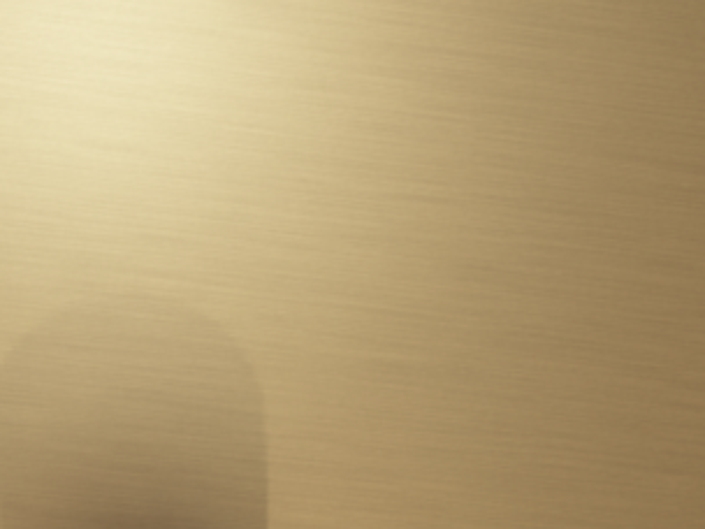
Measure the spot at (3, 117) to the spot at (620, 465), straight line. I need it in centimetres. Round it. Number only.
12
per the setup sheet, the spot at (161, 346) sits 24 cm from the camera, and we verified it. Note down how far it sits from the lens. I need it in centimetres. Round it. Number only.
24
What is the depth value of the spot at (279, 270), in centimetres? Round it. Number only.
24
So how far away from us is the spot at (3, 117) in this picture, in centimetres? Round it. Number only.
22
